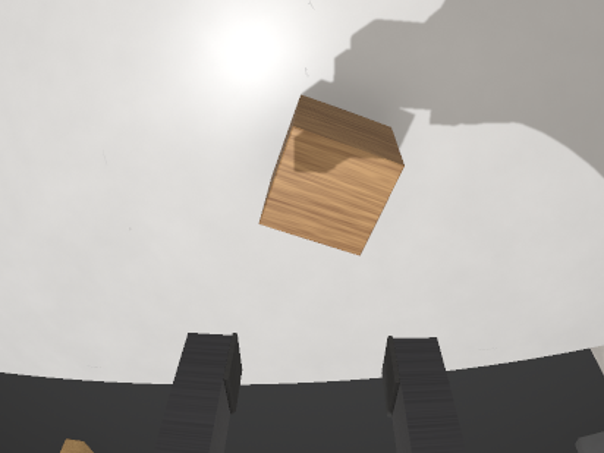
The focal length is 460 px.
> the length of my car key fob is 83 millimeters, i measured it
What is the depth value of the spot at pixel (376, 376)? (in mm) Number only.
388
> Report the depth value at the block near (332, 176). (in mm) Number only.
224
